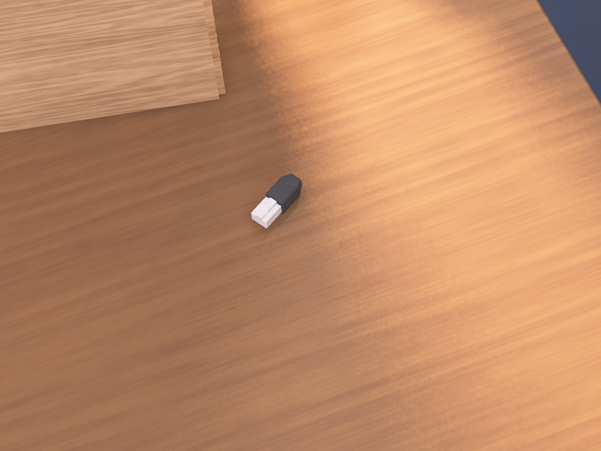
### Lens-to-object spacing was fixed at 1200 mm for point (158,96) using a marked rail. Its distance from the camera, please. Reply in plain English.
1200 mm, going by the figure you gave.

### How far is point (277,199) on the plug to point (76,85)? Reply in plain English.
180 mm

